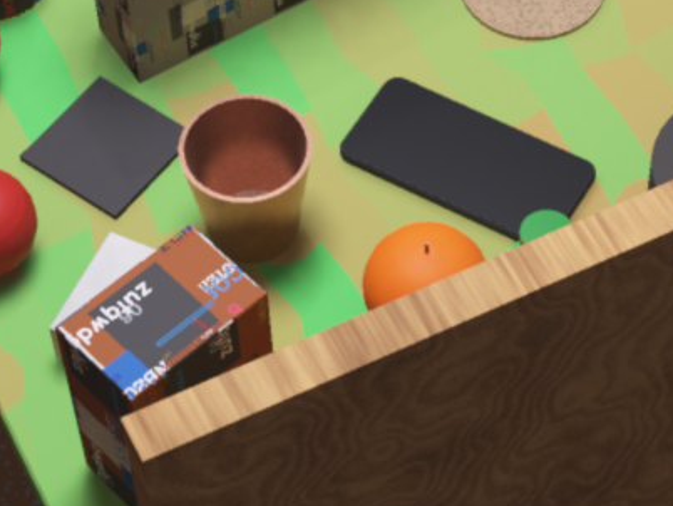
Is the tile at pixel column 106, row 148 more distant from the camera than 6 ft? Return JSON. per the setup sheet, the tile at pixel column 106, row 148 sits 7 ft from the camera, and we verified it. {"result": true}
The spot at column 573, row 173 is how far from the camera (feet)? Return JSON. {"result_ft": 7}
